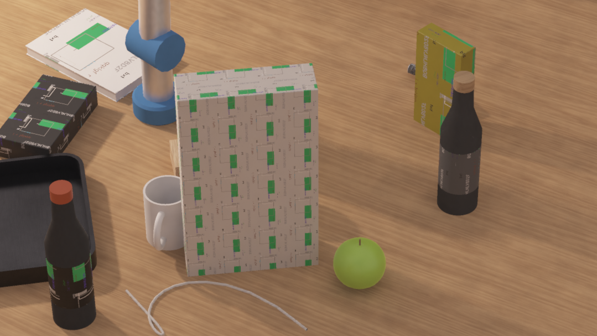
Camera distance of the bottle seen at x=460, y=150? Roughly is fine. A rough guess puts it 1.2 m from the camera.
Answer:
2.8 m
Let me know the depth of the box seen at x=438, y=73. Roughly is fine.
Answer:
3 m
